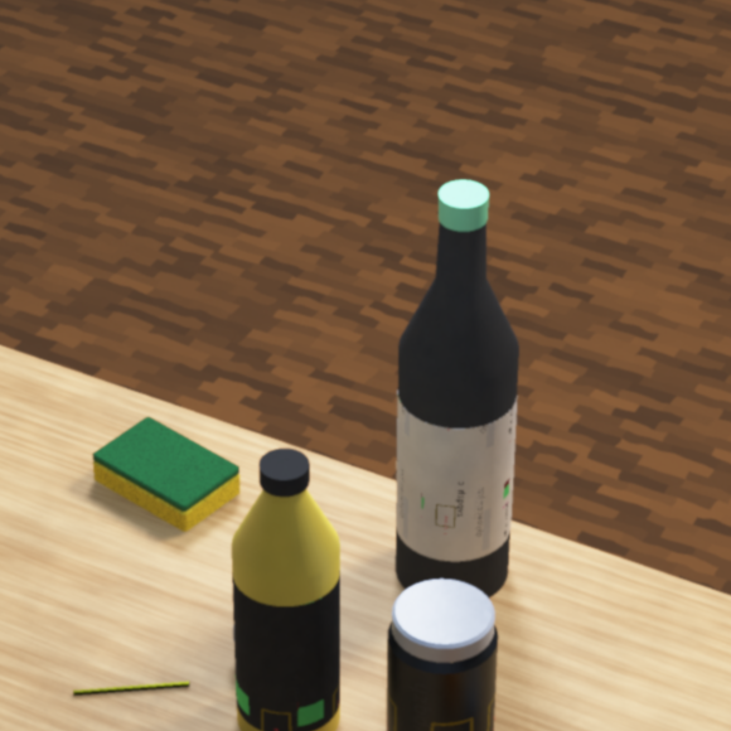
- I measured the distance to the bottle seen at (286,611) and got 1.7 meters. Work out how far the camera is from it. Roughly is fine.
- It's 1.7 meters away.
